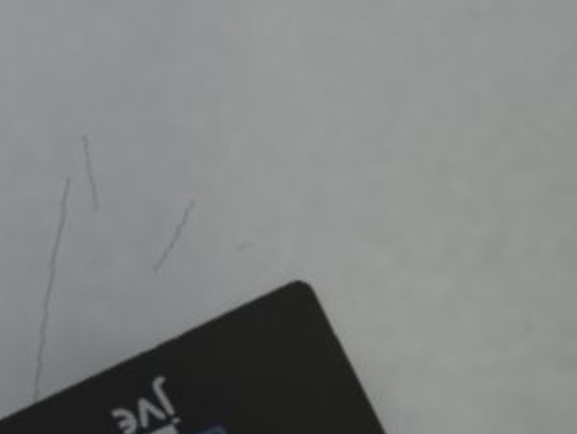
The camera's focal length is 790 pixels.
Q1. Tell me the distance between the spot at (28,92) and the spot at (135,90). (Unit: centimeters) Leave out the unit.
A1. 1.9

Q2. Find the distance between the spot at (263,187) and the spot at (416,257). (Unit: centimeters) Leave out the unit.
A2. 3.1

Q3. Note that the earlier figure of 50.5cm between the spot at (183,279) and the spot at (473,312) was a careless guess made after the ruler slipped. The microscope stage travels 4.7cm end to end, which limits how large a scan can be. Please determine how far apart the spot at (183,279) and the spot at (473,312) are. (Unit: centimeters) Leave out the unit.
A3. 5.5

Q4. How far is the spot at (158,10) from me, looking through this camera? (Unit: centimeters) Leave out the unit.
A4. 13.7

